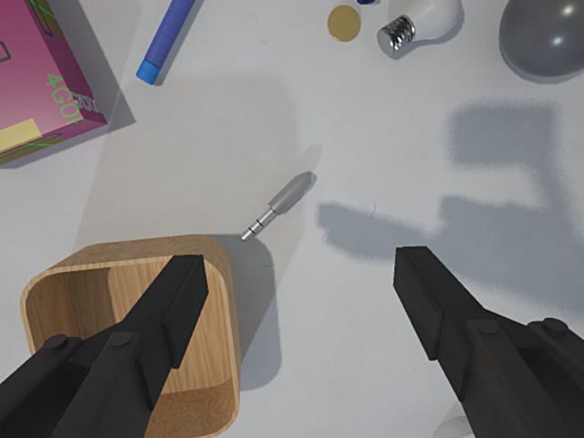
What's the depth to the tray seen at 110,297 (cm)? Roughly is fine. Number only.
24
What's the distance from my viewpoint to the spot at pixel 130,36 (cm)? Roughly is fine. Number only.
21
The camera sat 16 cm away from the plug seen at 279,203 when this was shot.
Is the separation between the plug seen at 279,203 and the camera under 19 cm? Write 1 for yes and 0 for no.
1
